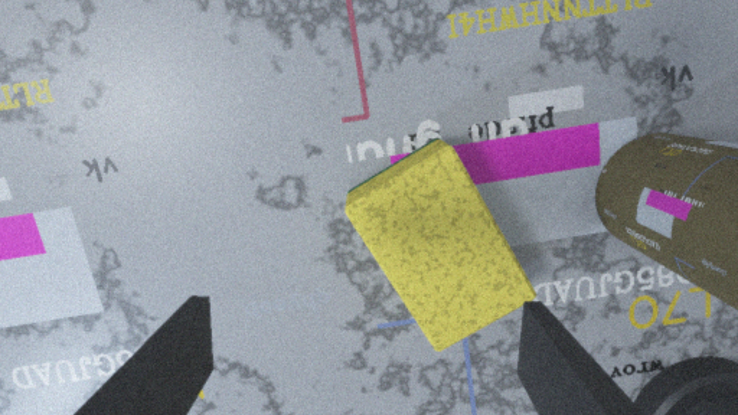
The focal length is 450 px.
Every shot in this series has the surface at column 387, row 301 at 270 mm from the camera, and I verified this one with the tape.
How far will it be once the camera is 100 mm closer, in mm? 170 mm.
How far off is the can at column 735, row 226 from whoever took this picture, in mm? 157 mm.
